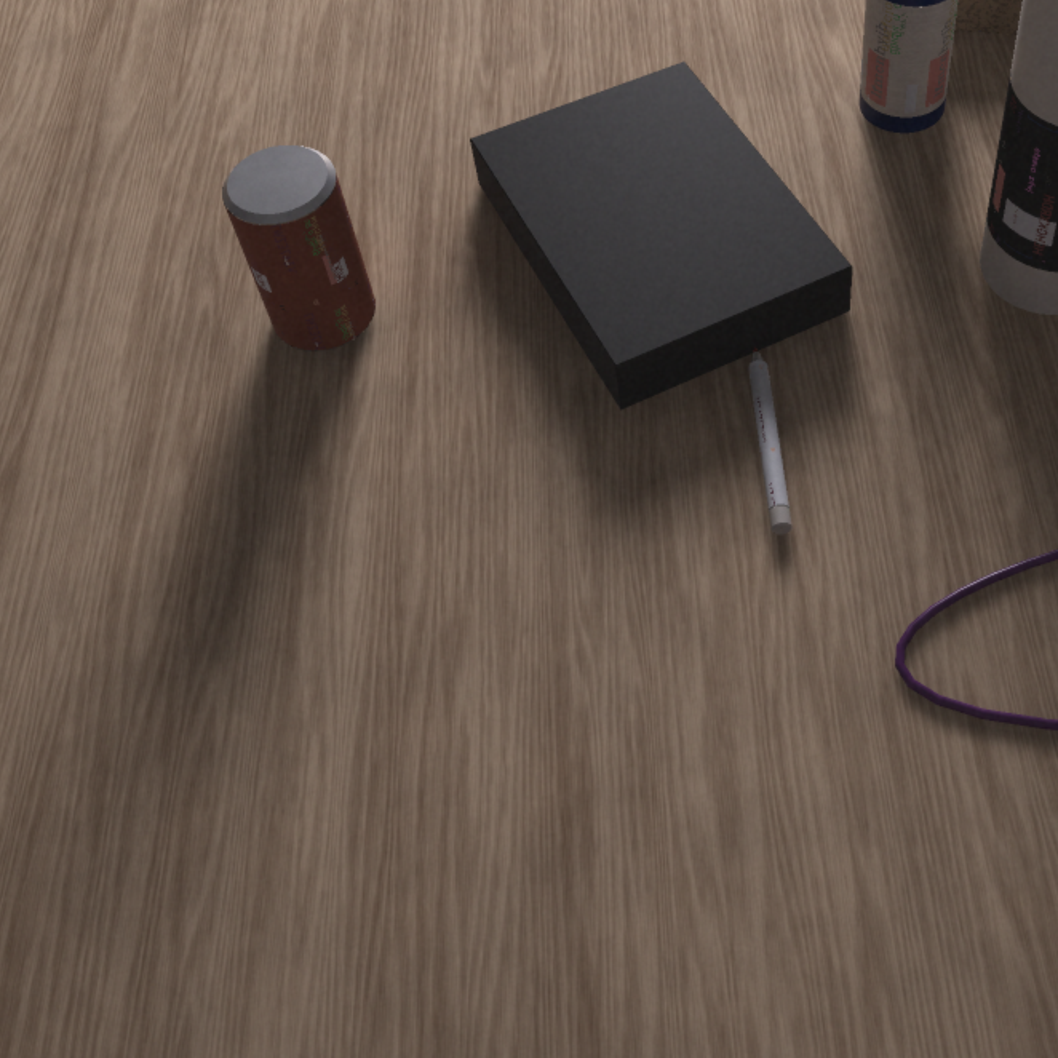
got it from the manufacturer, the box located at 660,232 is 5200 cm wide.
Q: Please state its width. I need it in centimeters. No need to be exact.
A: Roughly 17 cm. The 5200 cm figure must have the wrong number or unit.
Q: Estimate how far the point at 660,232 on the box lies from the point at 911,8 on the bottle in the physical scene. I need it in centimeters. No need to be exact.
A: 22 cm
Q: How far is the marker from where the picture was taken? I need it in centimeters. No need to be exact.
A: 86 cm
